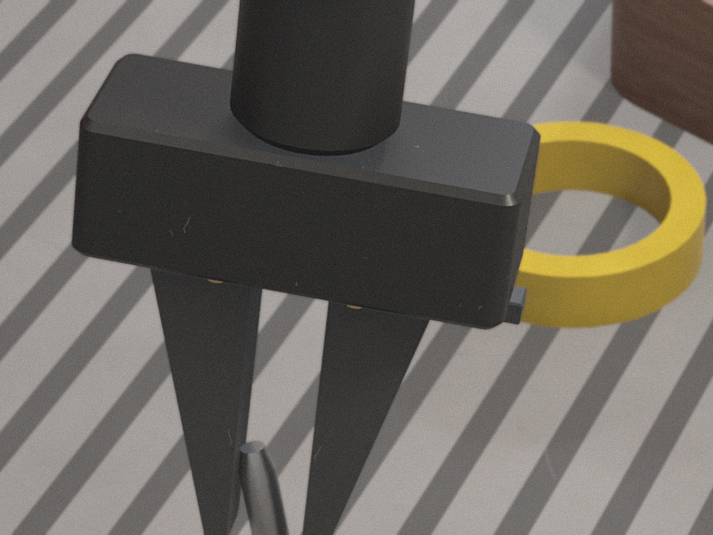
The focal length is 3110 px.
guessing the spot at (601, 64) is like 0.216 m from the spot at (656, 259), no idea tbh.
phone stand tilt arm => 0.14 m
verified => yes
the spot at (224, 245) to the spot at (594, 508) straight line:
0.374 m
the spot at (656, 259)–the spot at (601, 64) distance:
0.171 m
